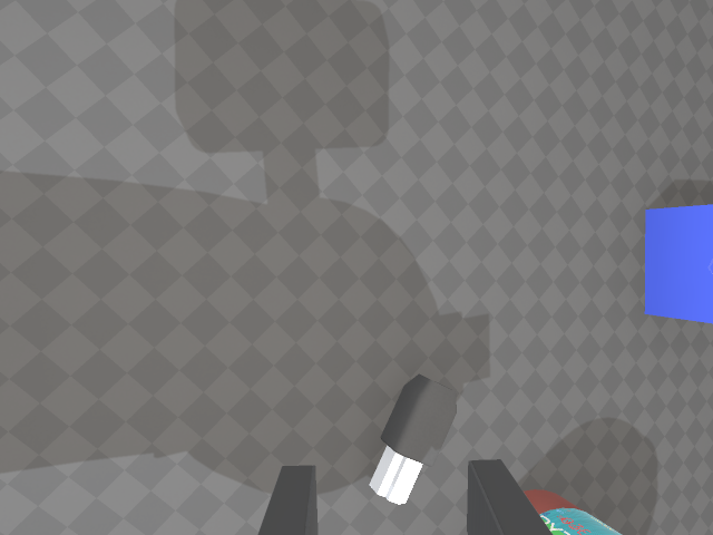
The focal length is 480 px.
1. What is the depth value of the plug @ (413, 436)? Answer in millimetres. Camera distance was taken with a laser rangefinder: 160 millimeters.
160 millimeters
